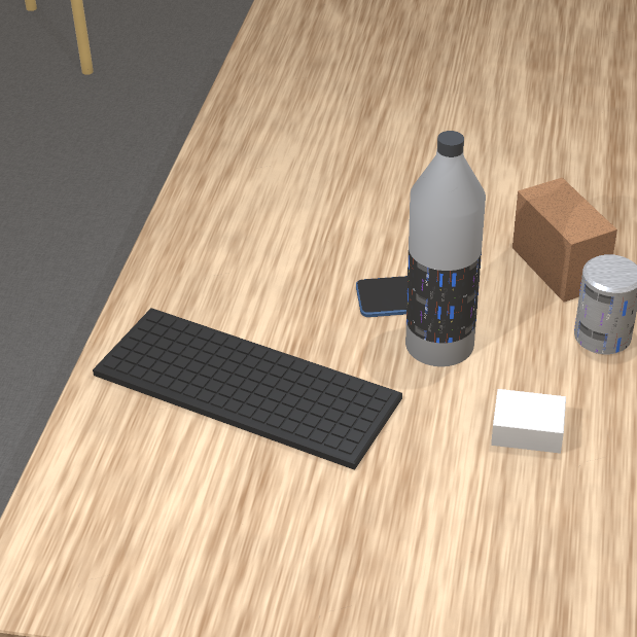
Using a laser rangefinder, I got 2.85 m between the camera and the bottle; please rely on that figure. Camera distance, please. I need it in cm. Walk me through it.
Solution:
Depth = 285.0 cm (given)
No estimate is needed, so the answer is 285.0 cm.
